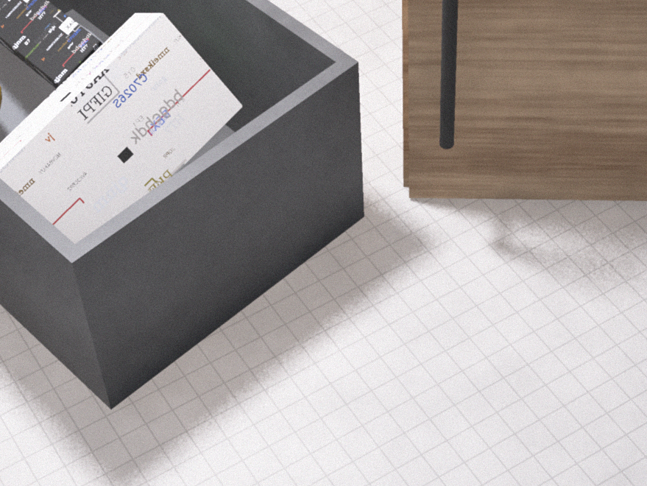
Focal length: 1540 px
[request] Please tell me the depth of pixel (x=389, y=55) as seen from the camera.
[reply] 135.3 cm
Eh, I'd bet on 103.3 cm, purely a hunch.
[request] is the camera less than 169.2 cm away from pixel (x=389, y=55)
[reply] yes
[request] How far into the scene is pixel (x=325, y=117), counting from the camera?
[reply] 111.4 cm
